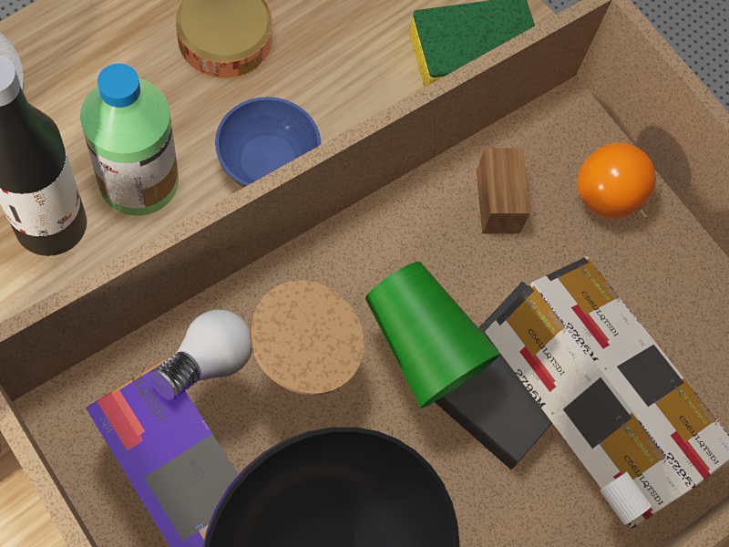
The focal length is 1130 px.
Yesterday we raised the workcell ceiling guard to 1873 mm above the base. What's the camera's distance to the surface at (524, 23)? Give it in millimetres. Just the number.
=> 1030
